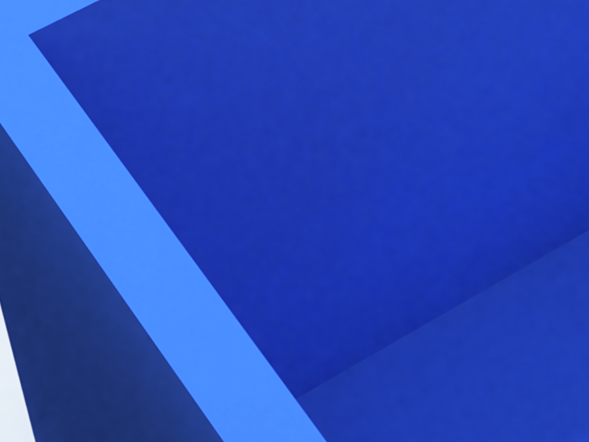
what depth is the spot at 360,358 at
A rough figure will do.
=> 47 cm
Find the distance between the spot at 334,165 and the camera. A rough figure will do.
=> 40 cm
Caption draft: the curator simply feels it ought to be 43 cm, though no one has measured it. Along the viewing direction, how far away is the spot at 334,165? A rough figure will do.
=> 40 cm
